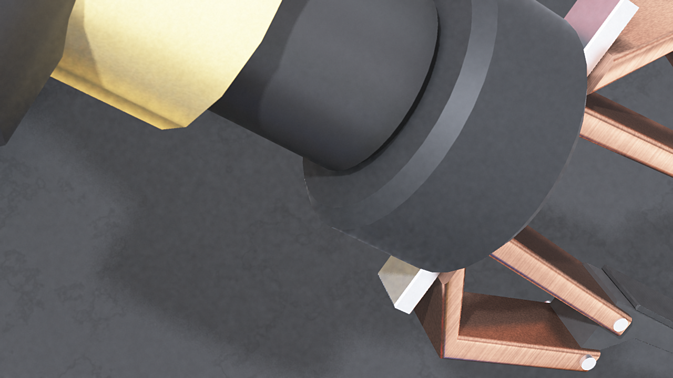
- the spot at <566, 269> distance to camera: 31.1 cm
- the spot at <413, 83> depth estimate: 25.3 cm
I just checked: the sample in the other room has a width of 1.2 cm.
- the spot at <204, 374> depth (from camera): 54.9 cm
